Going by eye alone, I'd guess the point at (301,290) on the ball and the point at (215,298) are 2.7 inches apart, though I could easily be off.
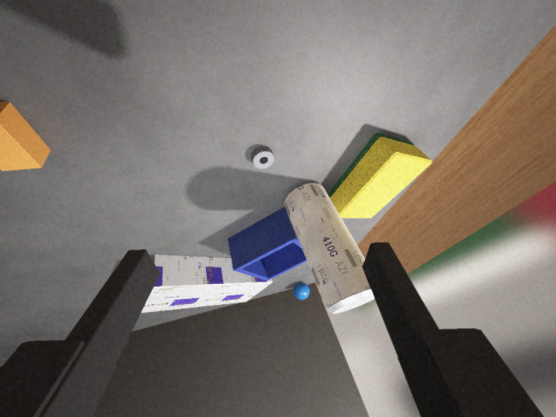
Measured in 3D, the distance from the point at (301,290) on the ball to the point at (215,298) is 10.5 inches.
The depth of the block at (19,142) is 4.7 inches.
